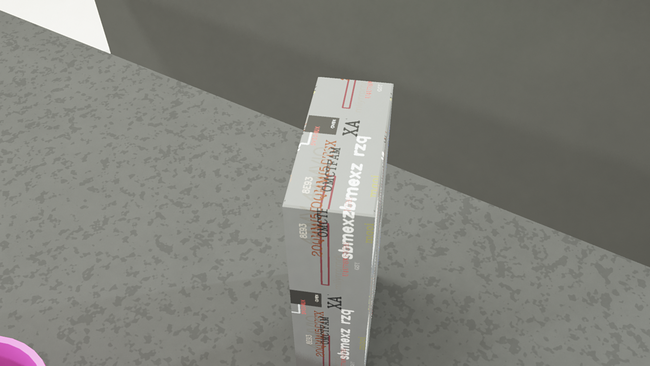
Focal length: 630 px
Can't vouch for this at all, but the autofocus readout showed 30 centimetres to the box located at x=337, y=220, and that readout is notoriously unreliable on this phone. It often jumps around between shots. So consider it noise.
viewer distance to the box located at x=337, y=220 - 26 centimetres
